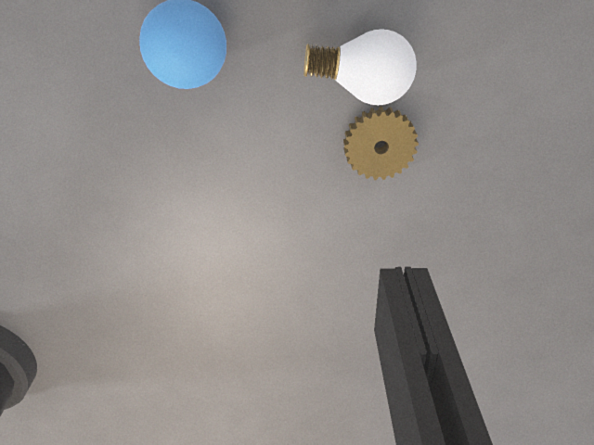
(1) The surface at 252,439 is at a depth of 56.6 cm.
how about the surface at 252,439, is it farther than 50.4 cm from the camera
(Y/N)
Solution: Y
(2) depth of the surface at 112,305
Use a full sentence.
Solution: The depth at the surface at 112,305 is 45.8 cm.
